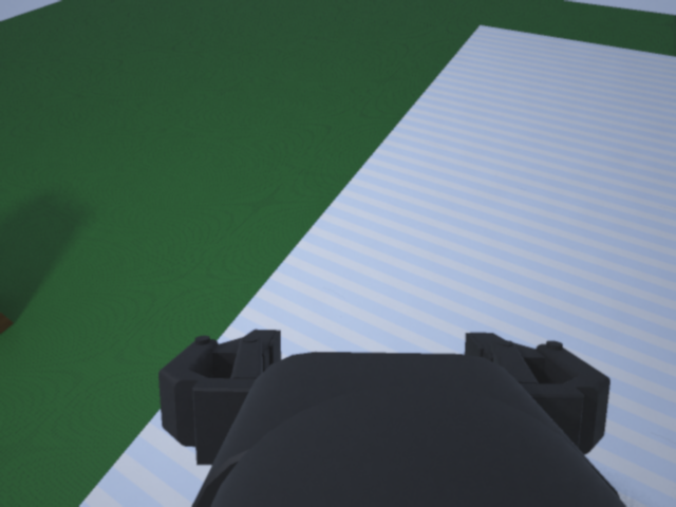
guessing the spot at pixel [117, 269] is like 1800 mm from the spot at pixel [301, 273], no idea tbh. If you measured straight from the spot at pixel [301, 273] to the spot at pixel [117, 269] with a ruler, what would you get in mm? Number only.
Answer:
1408
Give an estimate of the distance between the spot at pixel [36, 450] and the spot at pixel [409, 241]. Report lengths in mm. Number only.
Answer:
1298
